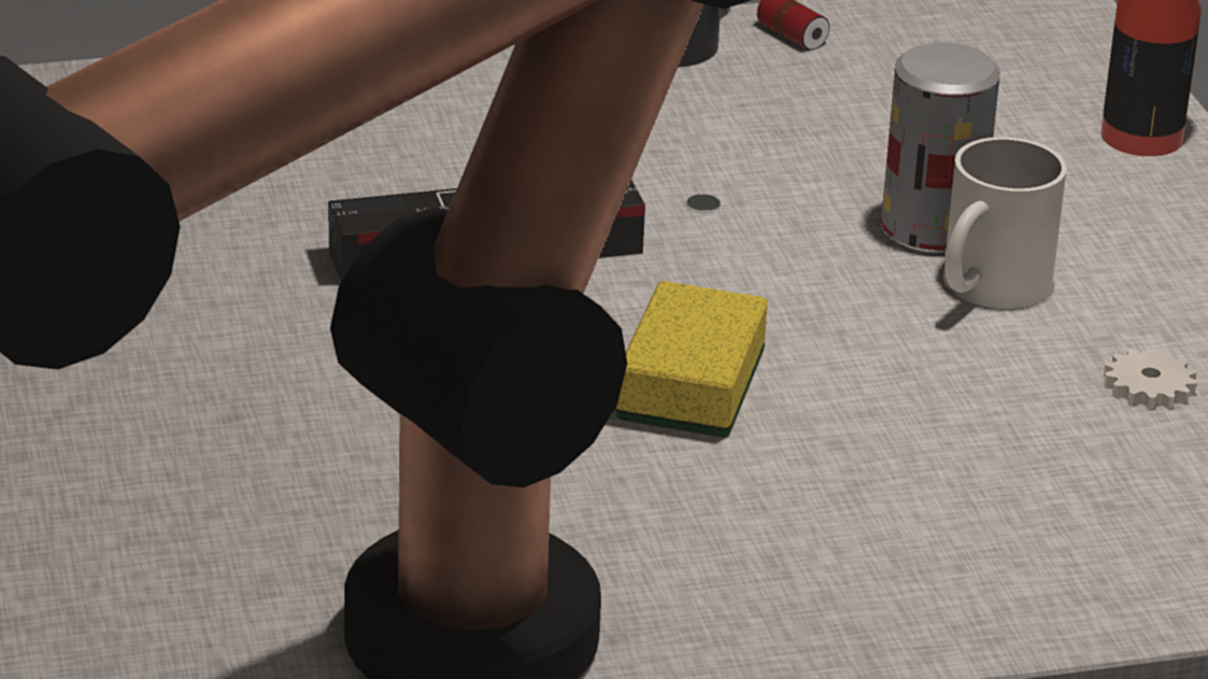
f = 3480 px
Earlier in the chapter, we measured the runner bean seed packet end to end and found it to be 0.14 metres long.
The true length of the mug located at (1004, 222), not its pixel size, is 0.11 metres.
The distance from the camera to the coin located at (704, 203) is 2.27 metres.
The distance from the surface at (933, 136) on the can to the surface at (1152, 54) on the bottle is 0.21 metres.
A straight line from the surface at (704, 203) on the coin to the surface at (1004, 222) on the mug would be 0.22 metres long.
